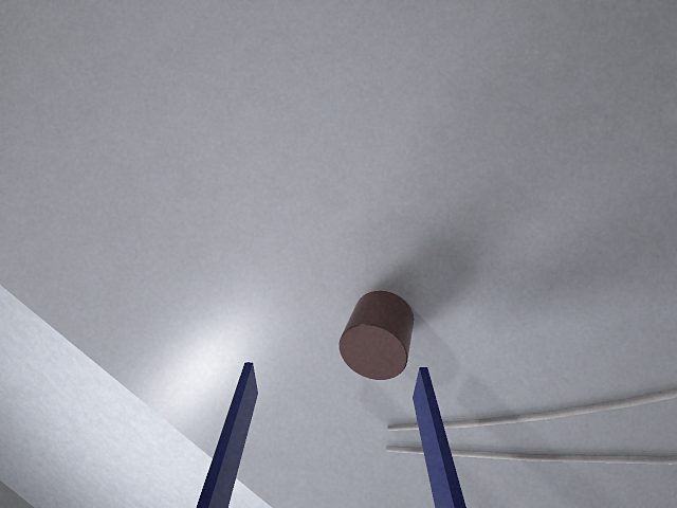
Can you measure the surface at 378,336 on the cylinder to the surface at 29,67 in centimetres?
22.7 cm
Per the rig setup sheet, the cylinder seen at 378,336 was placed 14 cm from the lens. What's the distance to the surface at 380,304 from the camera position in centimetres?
15.3 cm
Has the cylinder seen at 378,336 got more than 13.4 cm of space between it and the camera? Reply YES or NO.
YES
